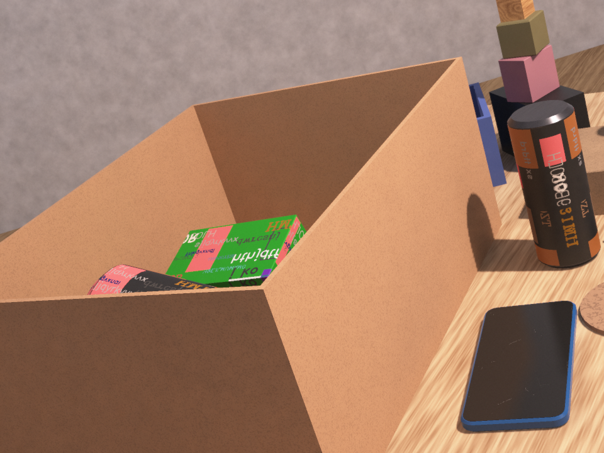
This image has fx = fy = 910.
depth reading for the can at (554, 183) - 73 cm.
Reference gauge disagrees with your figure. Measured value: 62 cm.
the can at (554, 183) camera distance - 62 cm.
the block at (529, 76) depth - 79 cm.
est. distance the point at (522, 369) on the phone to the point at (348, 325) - 12 cm.
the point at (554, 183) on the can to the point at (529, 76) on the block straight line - 20 cm.
